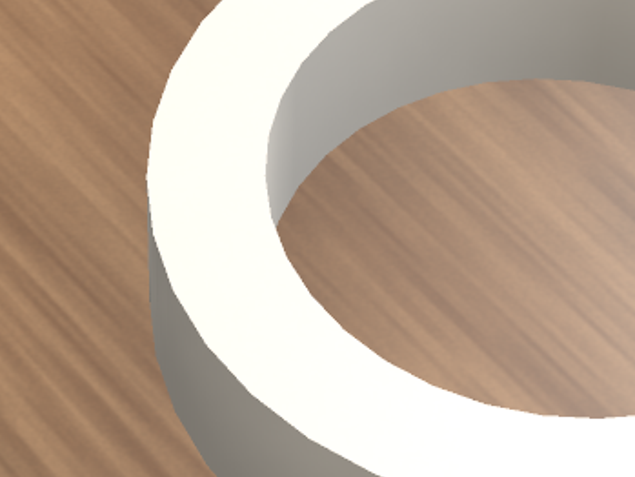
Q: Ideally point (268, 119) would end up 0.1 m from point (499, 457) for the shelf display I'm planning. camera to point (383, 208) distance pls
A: 0.455 m
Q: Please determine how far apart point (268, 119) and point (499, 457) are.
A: 0.059 m
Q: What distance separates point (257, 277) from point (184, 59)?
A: 0.037 m
